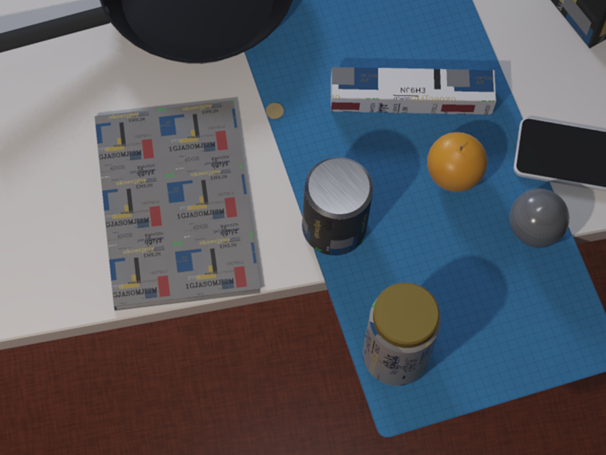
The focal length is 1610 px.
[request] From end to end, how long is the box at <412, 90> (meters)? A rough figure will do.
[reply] Roughly 0.2 m.
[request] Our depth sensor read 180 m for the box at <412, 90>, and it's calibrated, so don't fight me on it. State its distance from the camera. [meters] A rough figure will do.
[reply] 180 m can't be right. It looks like about 1.9 m.
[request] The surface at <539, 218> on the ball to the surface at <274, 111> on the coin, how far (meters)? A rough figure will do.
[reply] The distance is about 0.3 m.
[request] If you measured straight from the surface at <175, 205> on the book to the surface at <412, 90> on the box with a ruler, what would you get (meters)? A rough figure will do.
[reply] ~0.3 m
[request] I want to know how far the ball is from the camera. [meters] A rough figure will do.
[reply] It's 1.8 m away.
